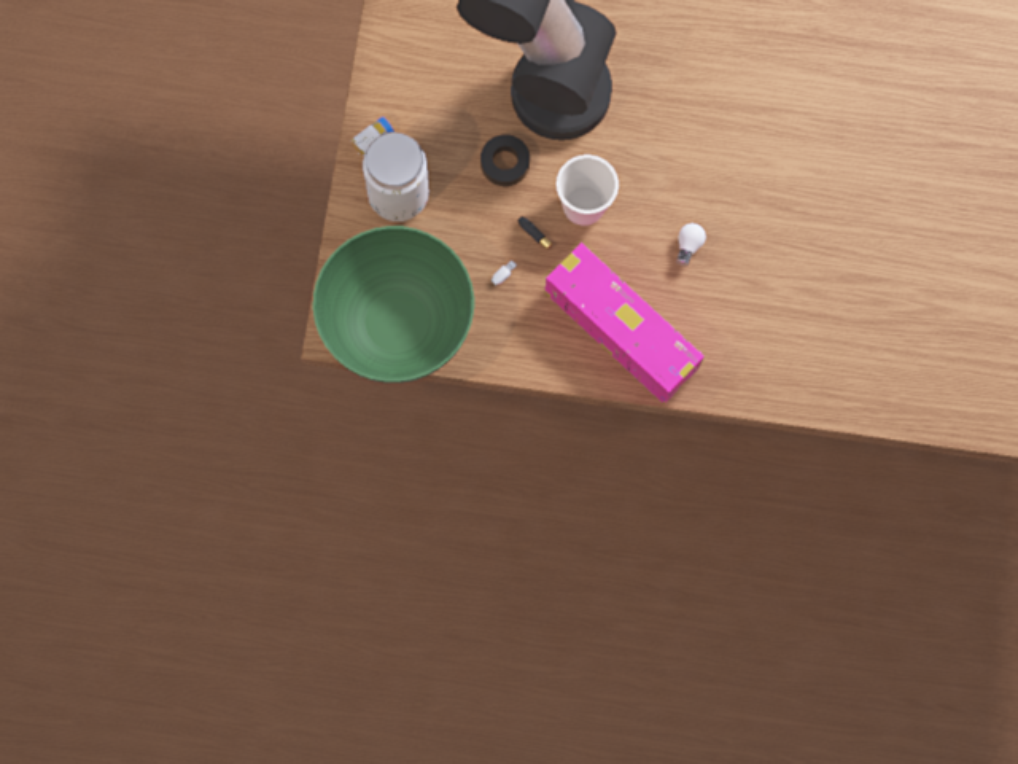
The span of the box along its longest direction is 0.21 m.
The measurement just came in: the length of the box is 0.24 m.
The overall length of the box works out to 0.24 m.
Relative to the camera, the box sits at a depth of 2.62 m.
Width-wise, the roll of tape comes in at 0.07 m.
